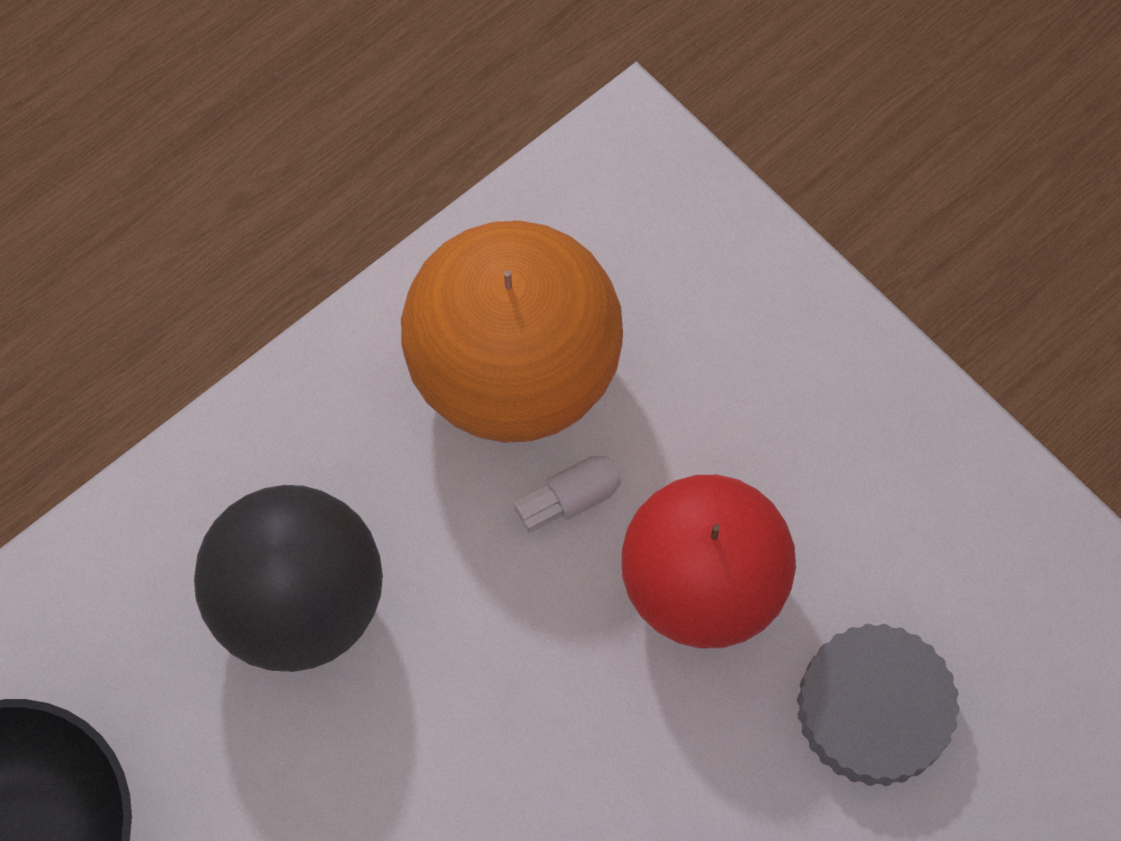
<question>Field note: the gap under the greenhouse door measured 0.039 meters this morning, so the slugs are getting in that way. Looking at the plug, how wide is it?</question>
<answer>It measures about 0.018 meters.</answer>
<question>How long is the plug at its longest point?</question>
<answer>Around 0.041 meters long.</answer>
